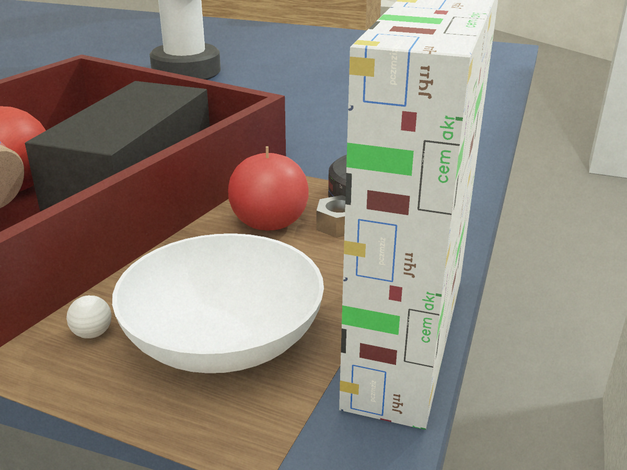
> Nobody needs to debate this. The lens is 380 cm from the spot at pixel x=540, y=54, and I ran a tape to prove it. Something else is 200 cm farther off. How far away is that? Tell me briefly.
That would be 580 cm.
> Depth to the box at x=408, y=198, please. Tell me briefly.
The depth of the box at x=408, y=198 is 33.9 cm.
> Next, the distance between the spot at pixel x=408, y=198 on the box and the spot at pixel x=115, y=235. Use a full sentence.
The spot at pixel x=408, y=198 on the box and the spot at pixel x=115, y=235 are 29.2 cm apart.
